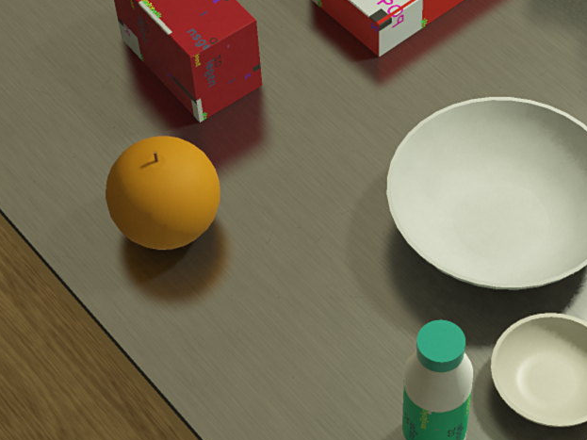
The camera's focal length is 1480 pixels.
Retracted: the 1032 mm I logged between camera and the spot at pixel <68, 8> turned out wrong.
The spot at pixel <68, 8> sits 1263 mm from the camera.
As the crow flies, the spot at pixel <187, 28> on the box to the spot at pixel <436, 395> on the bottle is 373 mm.
